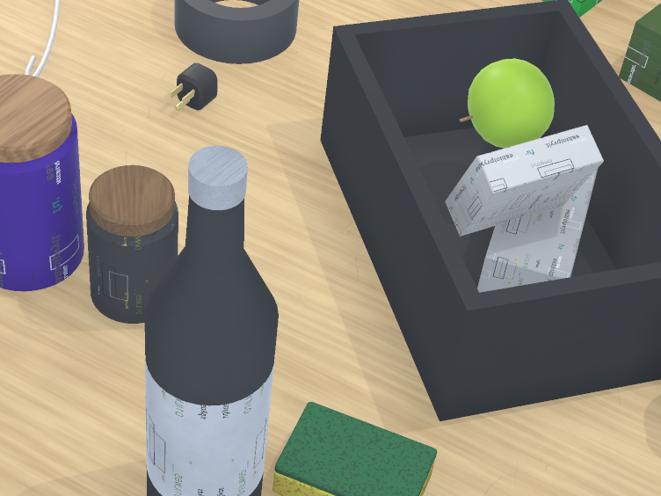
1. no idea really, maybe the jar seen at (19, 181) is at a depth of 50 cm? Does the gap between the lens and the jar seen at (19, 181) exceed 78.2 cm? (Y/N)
Y
